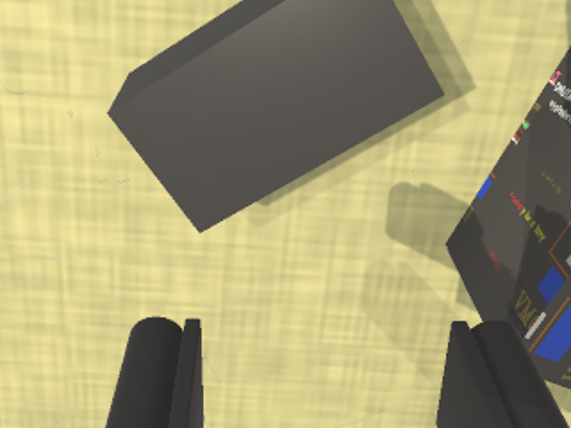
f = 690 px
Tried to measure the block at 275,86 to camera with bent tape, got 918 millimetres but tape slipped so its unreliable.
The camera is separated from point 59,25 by 180 millimetres.
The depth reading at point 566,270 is 160 millimetres.
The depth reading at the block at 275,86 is 158 millimetres.
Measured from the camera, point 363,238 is 216 millimetres away.
